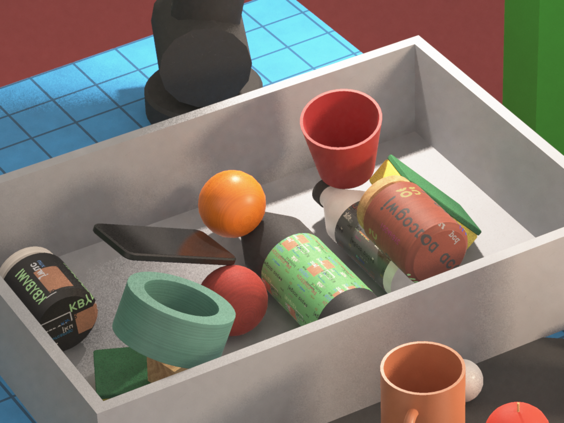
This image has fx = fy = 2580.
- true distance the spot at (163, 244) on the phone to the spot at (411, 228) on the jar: 0.25 m.
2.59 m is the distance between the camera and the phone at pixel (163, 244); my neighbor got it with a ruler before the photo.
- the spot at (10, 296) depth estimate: 2.52 m.
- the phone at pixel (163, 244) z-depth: 2.59 m.
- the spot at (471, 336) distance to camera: 2.57 m.
